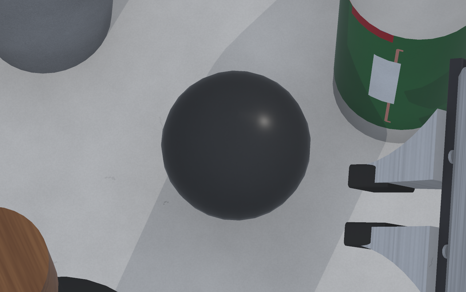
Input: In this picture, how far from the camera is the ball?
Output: around 60.9 centimetres
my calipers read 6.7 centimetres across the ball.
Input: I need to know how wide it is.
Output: 6.7 centimetres
